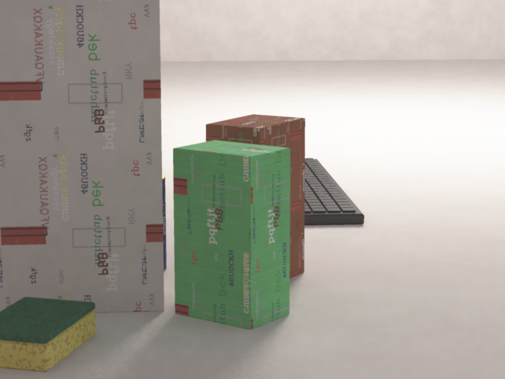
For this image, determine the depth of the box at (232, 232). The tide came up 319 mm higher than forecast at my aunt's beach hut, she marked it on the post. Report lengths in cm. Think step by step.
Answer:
Real size ≈ 10.9 cm
Opposite edges: (174, 235), (289, 235)
Size in pixels = 289 - 174 = 115 px
Focal length ≈ 1230 px
Depth = focal length * real size / size in pixels = 1230 * 10.9 / 115 = 116.6 cm
